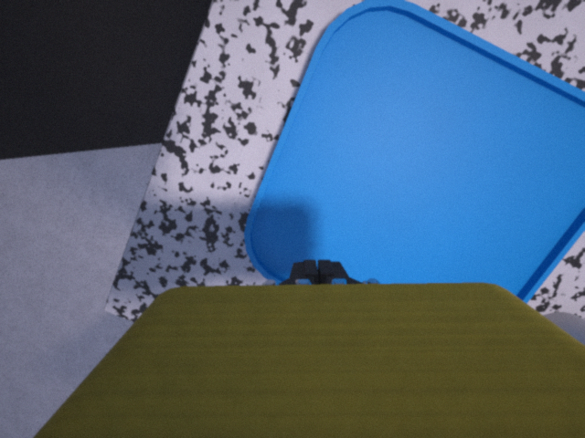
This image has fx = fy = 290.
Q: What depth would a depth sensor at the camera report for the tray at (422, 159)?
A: about 230 mm
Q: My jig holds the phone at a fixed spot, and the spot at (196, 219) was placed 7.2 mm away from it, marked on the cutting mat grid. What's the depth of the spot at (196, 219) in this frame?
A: That 7.2 mm doesn't fit this picture. I'd estimate 253 mm.
